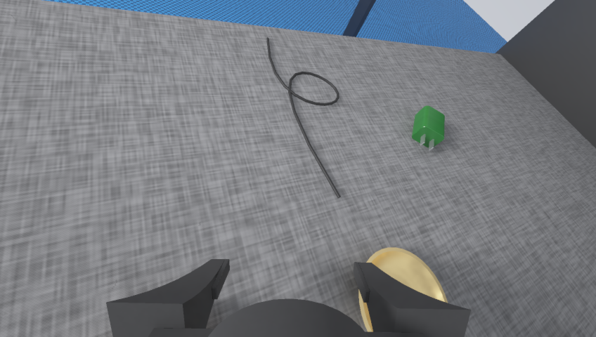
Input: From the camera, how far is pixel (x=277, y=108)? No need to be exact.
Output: Somewhere near 10 in.
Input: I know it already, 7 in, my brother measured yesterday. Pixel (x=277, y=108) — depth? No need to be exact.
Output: 7 in, as you mentioned.
